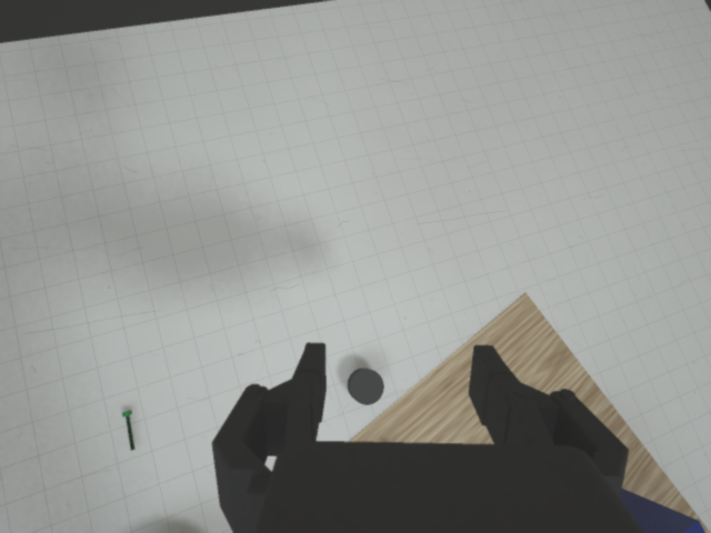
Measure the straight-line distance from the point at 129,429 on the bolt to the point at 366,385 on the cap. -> roughly 157 millimetres
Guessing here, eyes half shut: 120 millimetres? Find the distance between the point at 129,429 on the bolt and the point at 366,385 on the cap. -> roughly 157 millimetres
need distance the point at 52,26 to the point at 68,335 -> roughly 1377 millimetres
